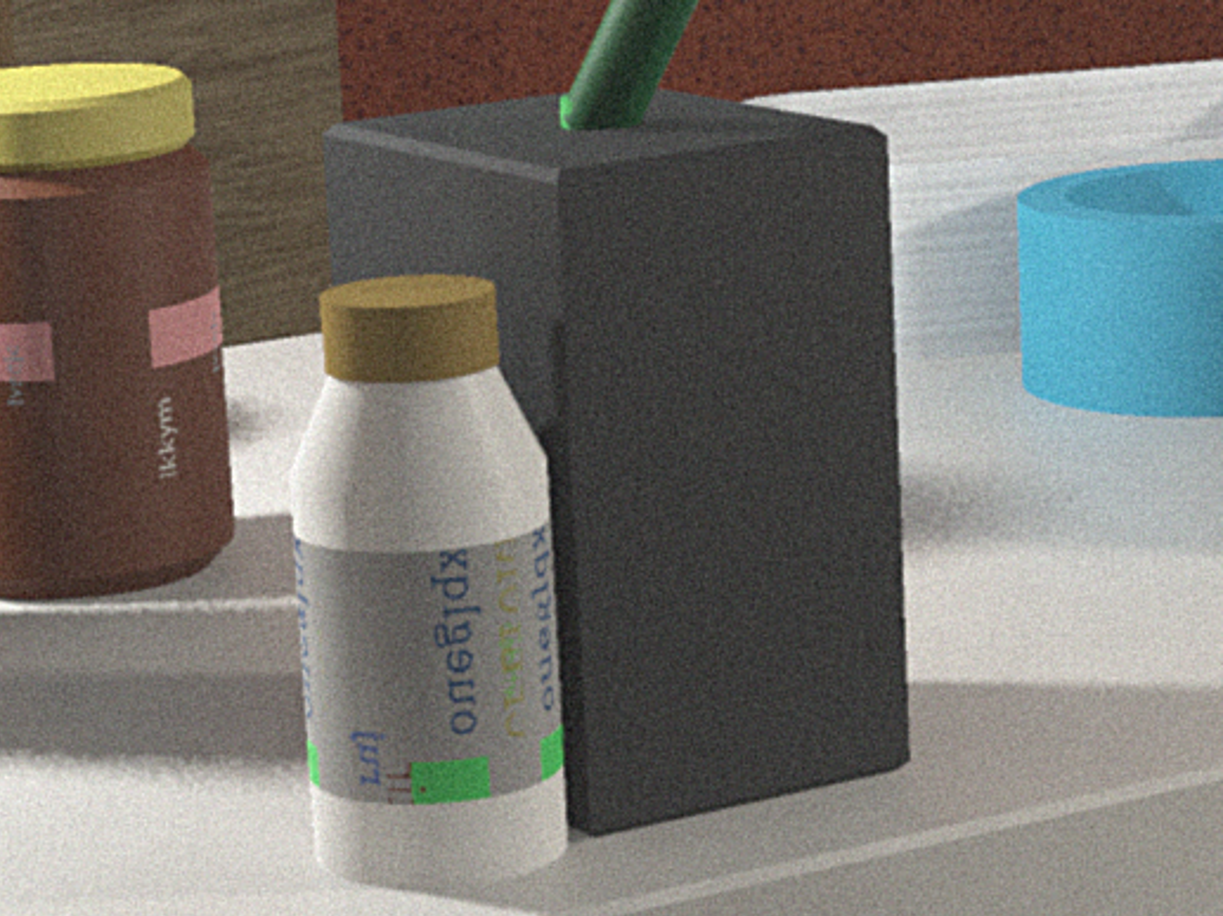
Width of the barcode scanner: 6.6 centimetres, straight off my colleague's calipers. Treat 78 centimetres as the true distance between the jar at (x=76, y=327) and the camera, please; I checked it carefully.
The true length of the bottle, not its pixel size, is 8 centimetres.
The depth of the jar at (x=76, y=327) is 78 centimetres.
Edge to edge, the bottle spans 3 centimetres.
